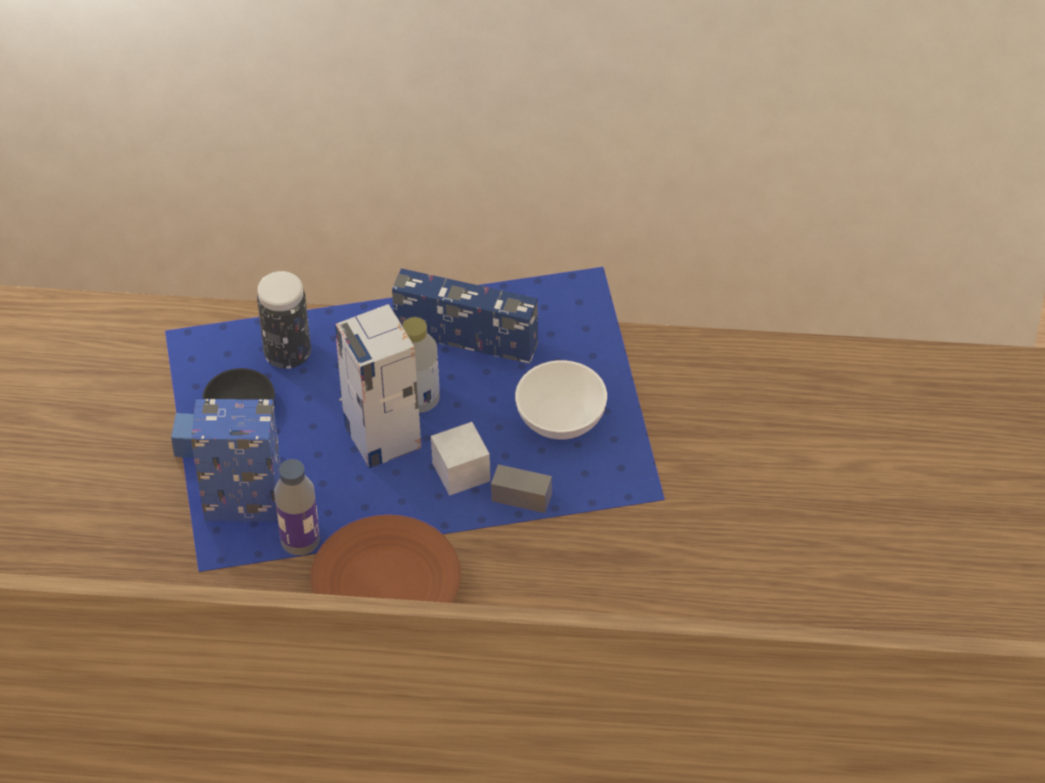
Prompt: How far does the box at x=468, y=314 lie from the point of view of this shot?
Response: Roughly 12.5 feet.

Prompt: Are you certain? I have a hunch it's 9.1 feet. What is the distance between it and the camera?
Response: Roughly 12.5 feet.

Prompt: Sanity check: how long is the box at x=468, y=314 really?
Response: Roughly 0.6 feet.

